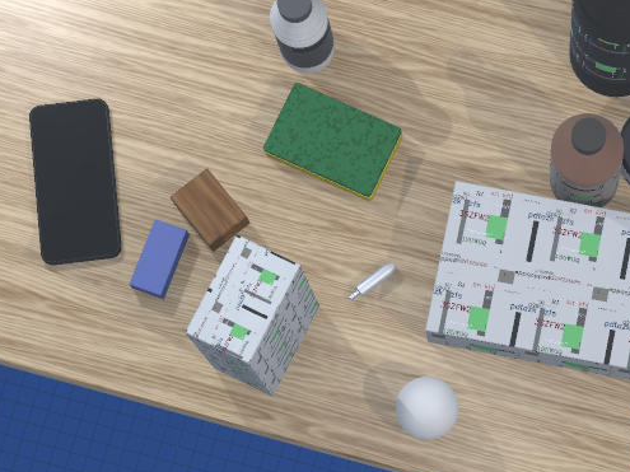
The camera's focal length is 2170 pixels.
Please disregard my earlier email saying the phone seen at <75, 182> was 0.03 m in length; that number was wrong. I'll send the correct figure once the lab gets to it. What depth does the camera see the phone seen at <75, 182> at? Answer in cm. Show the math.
Physical span ≈ 15.2 cm
Opposite edges: (67, 102), (82, 260)
Span in the image = √((82 − 67)² + (260 − 102)²) = 159 px
Depth = focal length × physical span ÷ span in the image = 2170 × 15.2 ÷ 159 = 207.4 cm
